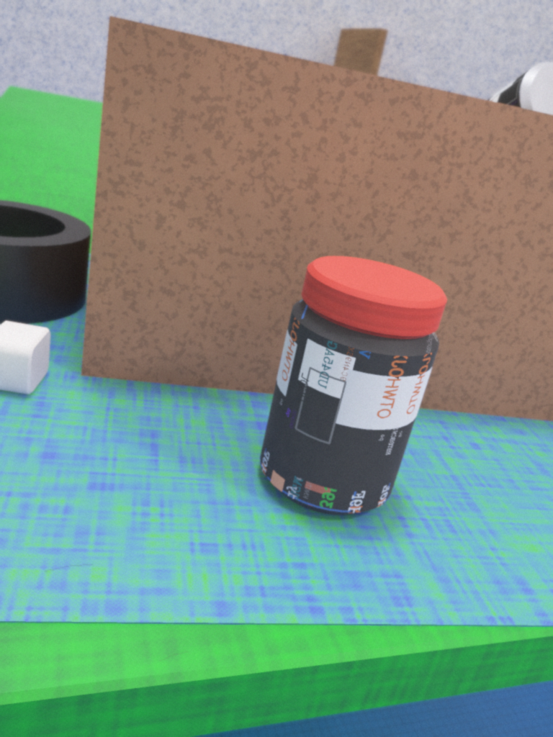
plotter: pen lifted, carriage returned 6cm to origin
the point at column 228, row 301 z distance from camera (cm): 34
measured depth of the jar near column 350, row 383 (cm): 24
